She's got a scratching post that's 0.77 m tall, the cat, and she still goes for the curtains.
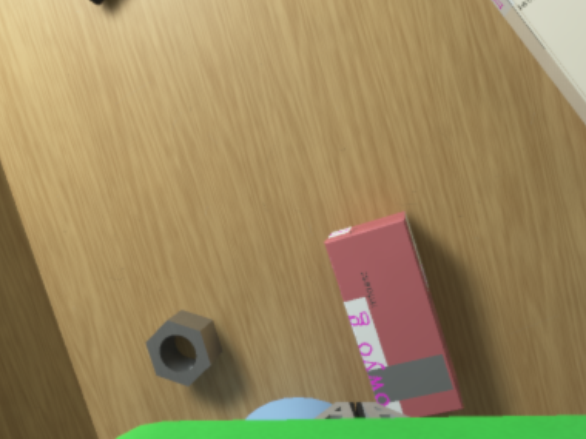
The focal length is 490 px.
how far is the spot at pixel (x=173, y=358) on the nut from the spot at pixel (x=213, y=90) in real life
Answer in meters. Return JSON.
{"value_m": 0.143}
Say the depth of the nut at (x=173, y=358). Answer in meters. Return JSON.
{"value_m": 0.264}
